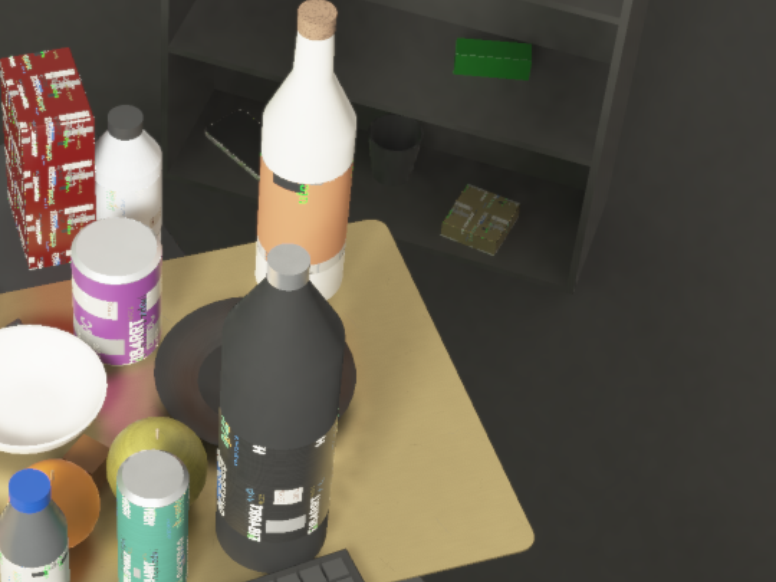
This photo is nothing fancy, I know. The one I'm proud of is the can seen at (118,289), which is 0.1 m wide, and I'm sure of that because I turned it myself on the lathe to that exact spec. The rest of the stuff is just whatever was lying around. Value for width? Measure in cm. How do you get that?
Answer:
Physical size = 10.0 cm (from the question)
No estimate is needed, so the answer is 10.0 cm.
